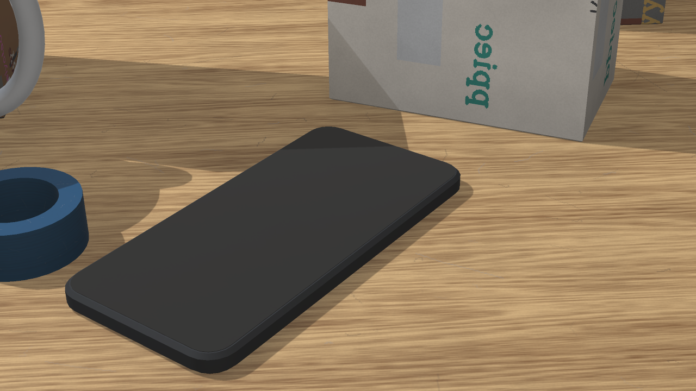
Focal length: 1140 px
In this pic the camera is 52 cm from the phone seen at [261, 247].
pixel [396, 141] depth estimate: 63 cm.
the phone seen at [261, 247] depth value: 52 cm.
